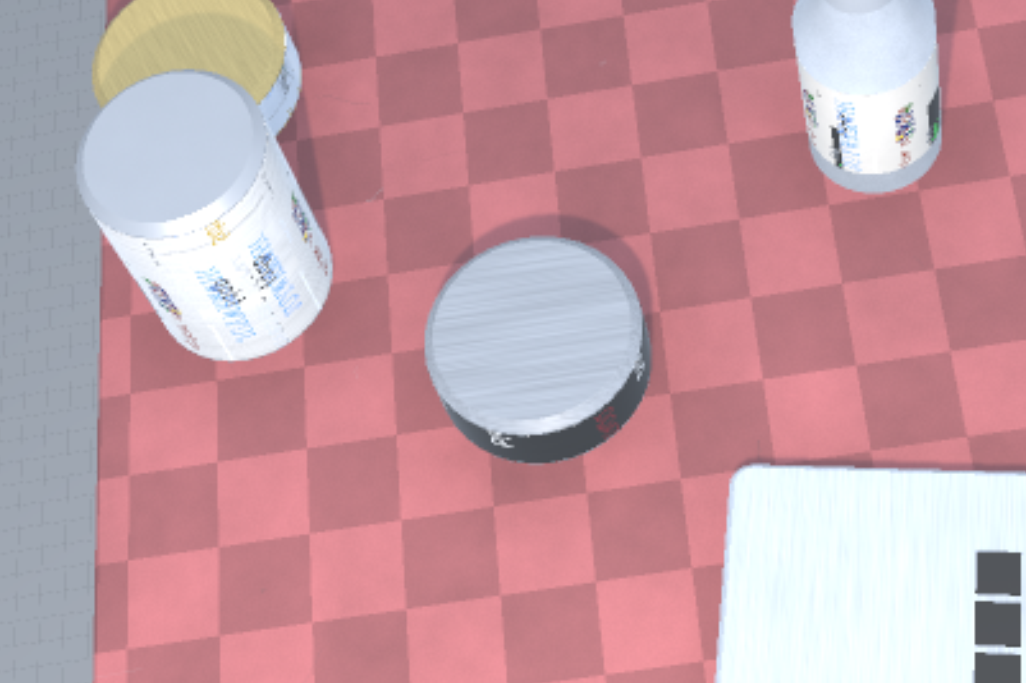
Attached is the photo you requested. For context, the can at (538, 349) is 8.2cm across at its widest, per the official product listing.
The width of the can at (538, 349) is 8.2cm.
